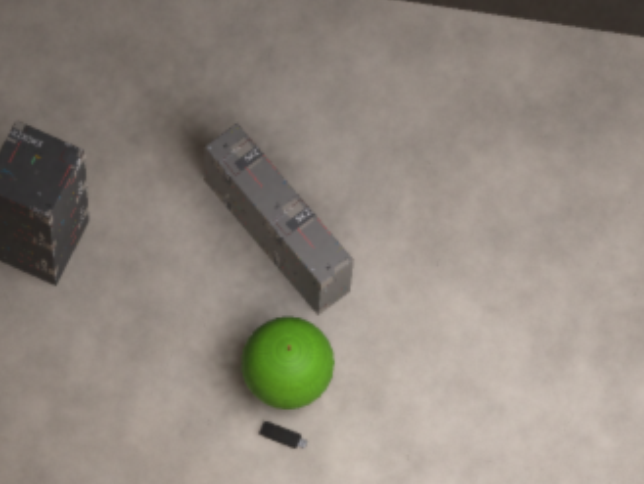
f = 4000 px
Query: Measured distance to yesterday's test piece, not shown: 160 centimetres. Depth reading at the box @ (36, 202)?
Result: roughly 344 centimetres
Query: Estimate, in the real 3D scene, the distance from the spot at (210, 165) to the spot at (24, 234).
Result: roughly 19 centimetres
